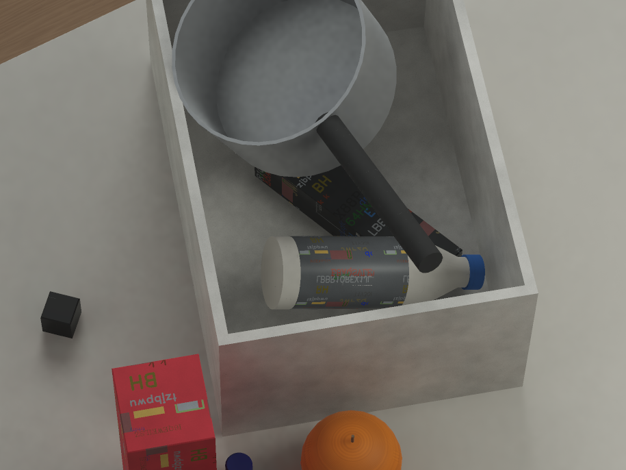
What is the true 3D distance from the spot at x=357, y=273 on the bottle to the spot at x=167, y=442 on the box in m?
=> about 0.26 meters
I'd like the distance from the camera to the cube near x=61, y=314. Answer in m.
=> about 2.46 meters
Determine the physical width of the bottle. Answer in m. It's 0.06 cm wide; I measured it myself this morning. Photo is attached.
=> 0.06 cm can't be right. It looks like about 0.06 meters.
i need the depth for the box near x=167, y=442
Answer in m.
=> about 2.22 meters
